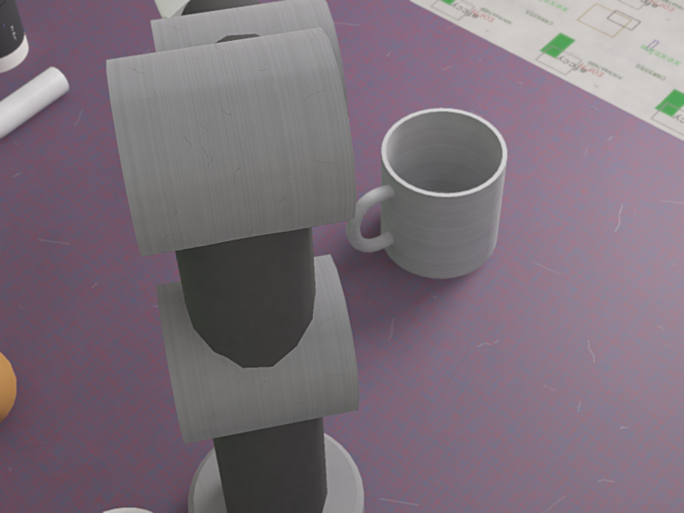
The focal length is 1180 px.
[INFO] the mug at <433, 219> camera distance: 33.1 in.
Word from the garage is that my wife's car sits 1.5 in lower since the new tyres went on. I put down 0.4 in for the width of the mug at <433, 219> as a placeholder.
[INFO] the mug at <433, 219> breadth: 3.8 in.
